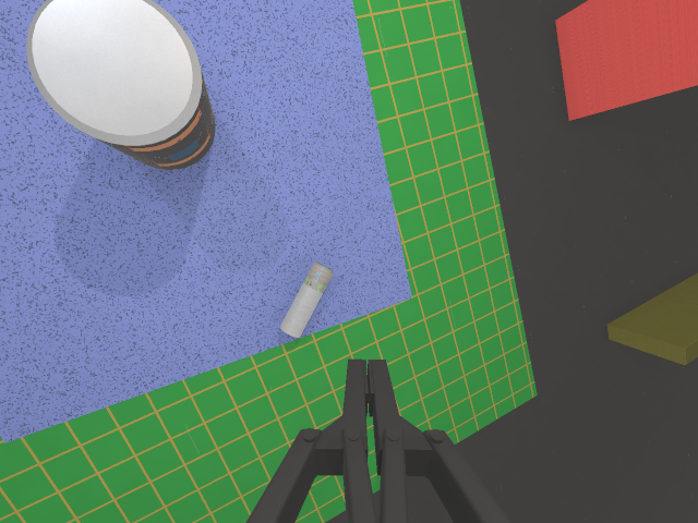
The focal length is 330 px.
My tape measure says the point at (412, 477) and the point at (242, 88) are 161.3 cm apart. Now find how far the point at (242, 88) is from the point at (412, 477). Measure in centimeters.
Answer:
161.3 cm.
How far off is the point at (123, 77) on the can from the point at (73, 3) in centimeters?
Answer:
3.4 cm.
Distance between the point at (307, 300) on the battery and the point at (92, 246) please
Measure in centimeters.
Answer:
17.5 cm.
